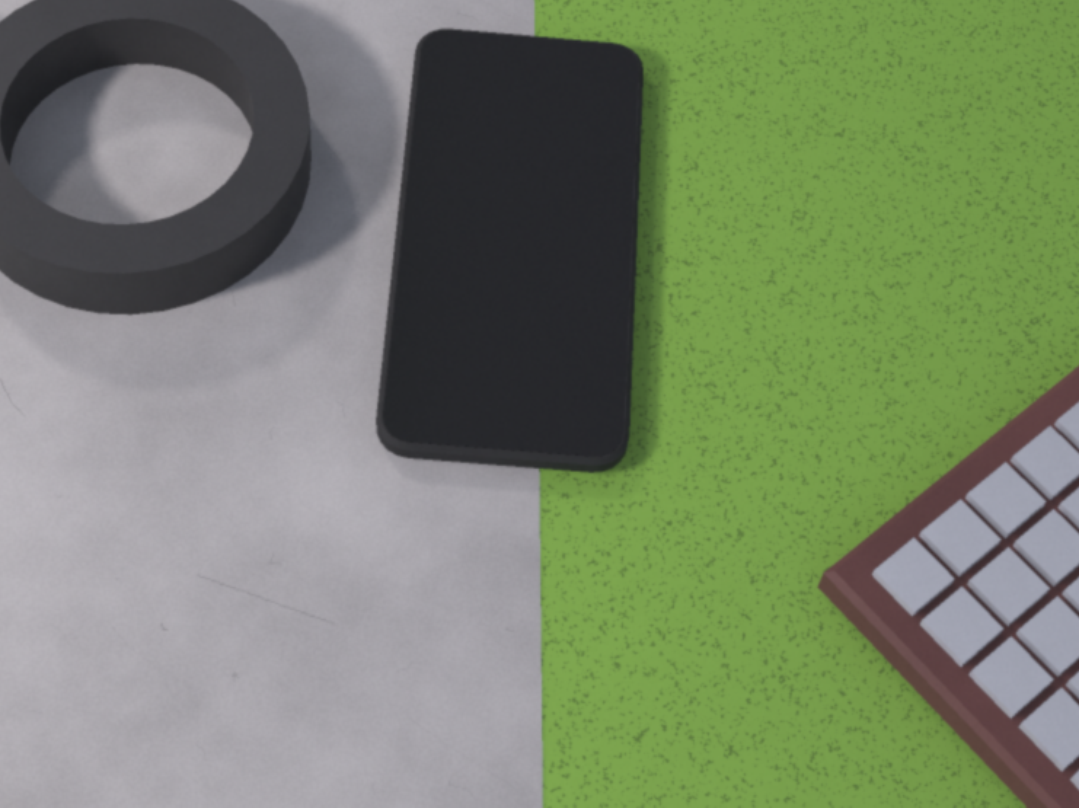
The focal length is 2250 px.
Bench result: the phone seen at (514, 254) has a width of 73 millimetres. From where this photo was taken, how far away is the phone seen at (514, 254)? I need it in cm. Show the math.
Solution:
True size: about 7.3 cm (from the question)
Endpoints: (395, 240), (635, 259)
Size in pixels = sqrt((635 - 395)^2 + (259 - 240)^2) = 241 px
Depth = focal length * true size / size in pixels = 2250 * 7.3 / 241 = 68.2 cm
